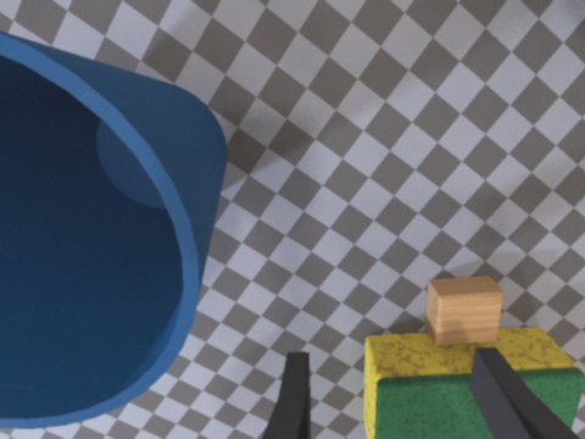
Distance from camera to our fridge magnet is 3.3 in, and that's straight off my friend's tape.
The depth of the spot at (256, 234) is 7.4 in.
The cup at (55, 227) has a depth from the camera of 5.5 in.
